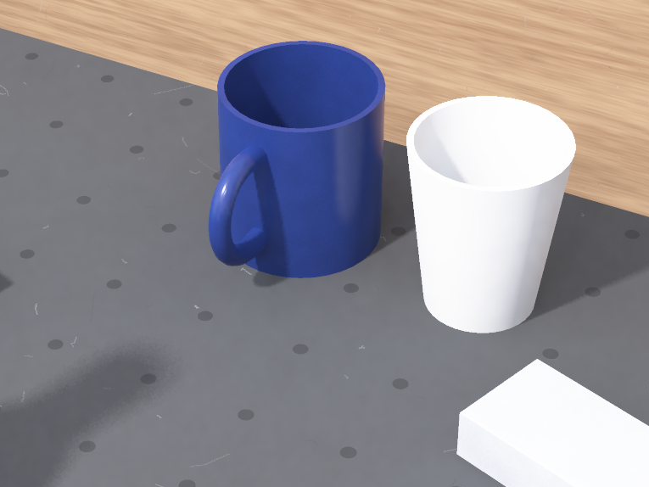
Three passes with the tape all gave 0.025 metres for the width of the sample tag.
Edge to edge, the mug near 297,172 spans 0.073 metres.
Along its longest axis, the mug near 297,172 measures 0.109 metres.
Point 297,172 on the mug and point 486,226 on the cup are 0.092 metres apart.
